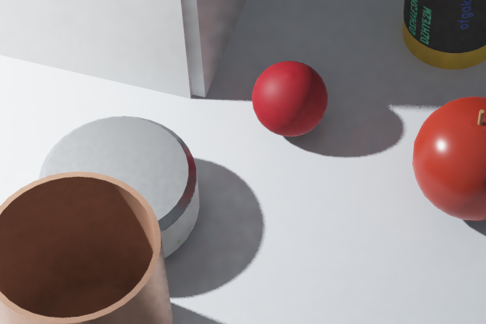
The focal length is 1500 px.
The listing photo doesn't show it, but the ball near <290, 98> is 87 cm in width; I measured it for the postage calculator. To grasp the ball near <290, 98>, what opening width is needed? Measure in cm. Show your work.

87 cm can't be right, so I'll go by the picture.
Distance ≈ 83.8 cm
Endpoints: (252, 98), (327, 98)
Size in pixels = 327 − 252 = 75 px
Physical size = distance × size in pixels ÷ focal length = 83.8 × 75 ÷ 1500 = 4.2 cm
